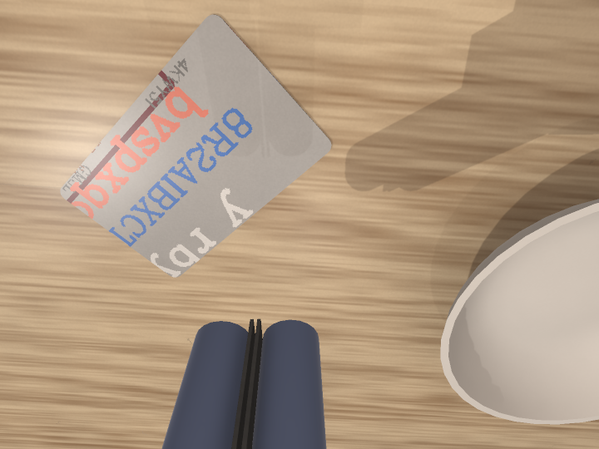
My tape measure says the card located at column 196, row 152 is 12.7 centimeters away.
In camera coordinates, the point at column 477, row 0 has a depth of 10.4 centimeters.
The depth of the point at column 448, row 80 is 11.5 centimeters.
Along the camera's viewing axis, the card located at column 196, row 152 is 12.7 centimeters out.
